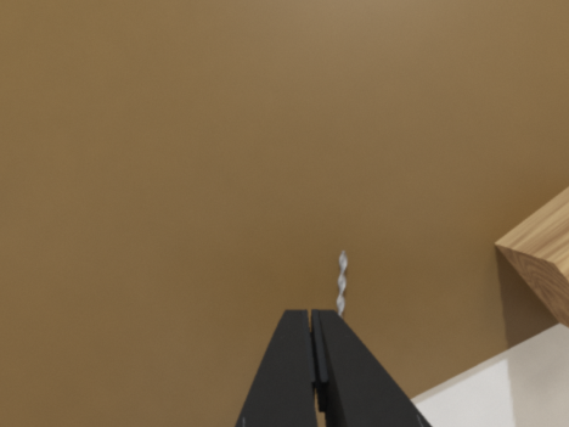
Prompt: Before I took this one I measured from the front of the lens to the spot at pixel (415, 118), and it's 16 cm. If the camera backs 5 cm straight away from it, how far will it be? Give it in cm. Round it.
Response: 21 cm

